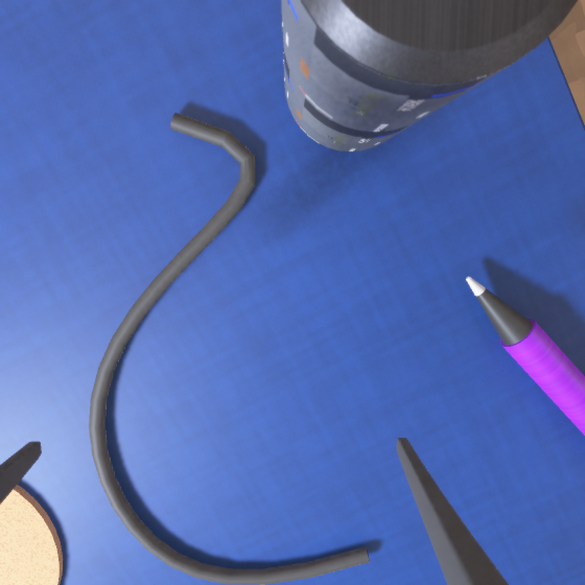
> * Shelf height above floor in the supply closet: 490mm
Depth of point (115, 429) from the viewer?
236mm
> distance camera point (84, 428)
236mm
